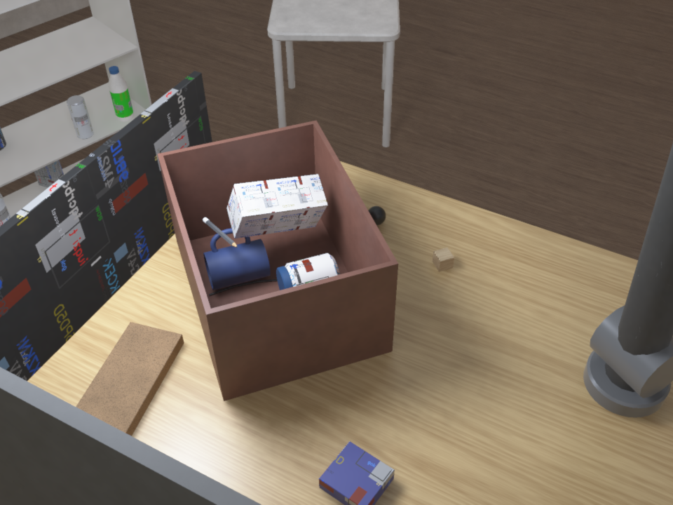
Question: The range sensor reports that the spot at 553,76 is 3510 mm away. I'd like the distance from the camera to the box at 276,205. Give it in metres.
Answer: That's 1.49 meters.

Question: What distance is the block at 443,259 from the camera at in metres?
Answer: The depth is 1.61 meters.

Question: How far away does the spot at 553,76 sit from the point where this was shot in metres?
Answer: The camera is 3.51 meters from the spot at 553,76.

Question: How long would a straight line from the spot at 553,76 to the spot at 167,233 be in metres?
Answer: I get 2.19 meters.

